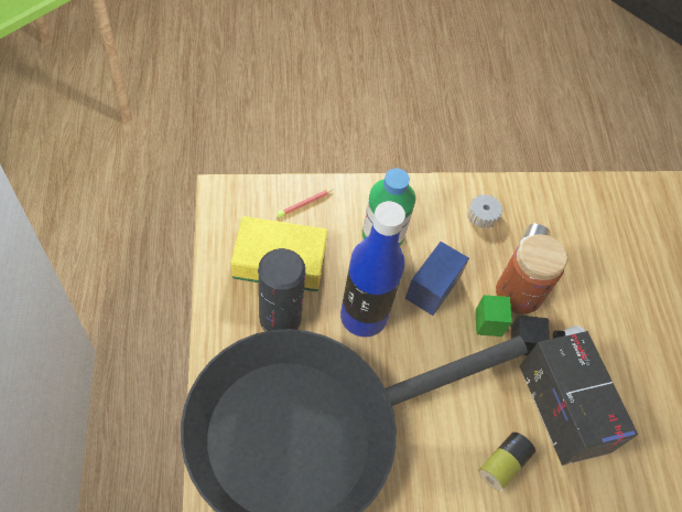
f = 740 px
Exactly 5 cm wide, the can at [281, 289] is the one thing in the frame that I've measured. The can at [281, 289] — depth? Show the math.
Physical size = 5.0 cm (as stated)
Edges: (259, 289), (303, 289)
Size in the image = 303 − 259 = 44 px
Distance = focal length × physical size / size in the image = 740 × 5.0 / 44 = 84.1 cm
